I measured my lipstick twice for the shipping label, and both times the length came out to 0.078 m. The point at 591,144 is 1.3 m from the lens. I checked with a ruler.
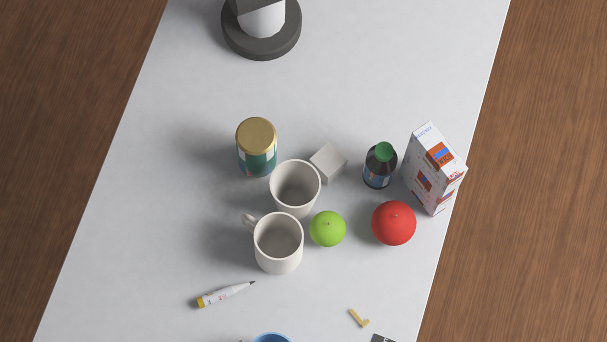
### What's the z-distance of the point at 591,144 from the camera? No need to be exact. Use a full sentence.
The z-distance from the camera to the point at 591,144 is 1.3 m.

